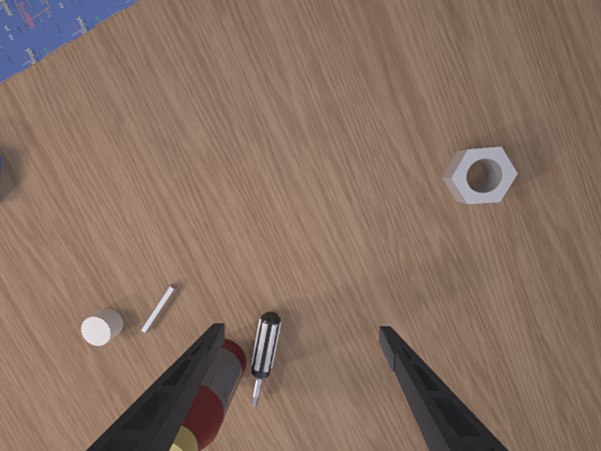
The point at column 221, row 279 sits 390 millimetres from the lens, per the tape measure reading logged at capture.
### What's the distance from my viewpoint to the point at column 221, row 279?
It's 390 millimetres away.

